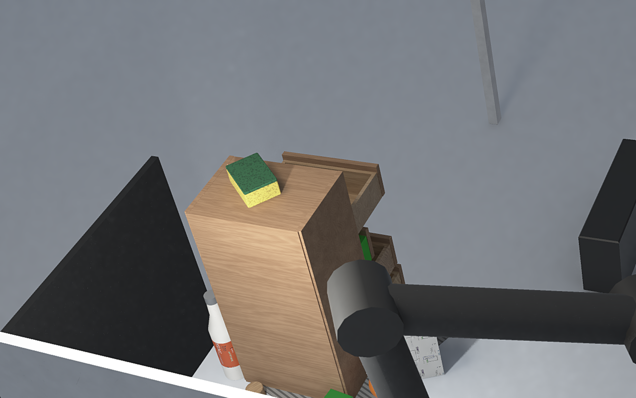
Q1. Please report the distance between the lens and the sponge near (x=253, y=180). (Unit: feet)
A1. roughly 7.6 feet

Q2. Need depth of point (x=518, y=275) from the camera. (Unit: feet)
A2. roughly 13.3 feet

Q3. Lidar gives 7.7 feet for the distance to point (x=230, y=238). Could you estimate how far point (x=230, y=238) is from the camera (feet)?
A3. 7.7 feet

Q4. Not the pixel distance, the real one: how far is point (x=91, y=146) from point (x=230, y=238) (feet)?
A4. roughly 9.9 feet

